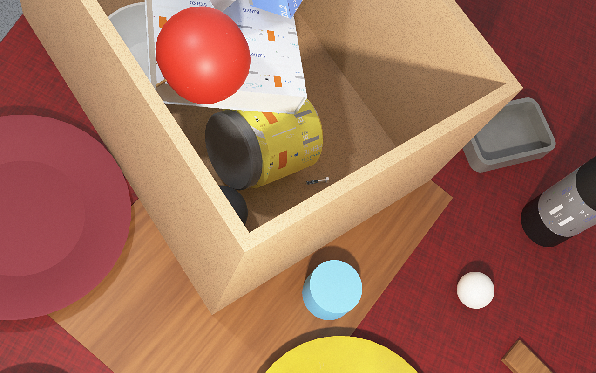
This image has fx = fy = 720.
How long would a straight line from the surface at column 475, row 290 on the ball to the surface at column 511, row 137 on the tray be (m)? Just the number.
0.225
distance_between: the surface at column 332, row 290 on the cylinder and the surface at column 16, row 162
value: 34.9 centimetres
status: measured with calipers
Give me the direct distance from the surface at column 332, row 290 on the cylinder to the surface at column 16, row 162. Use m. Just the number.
0.349
